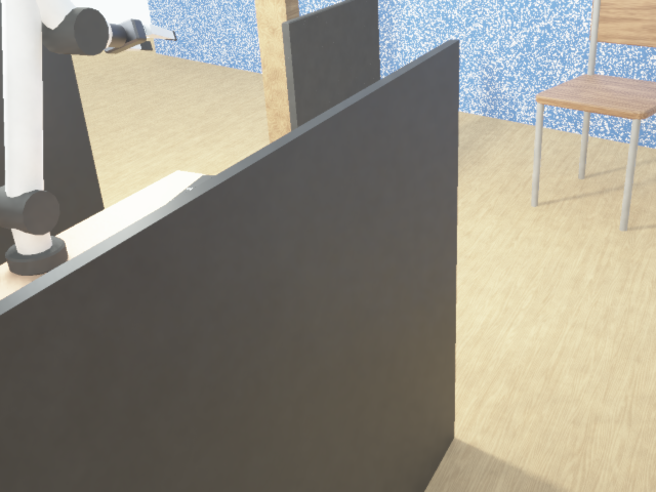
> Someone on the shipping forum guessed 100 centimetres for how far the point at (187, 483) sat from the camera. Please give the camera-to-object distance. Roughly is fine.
84 centimetres.
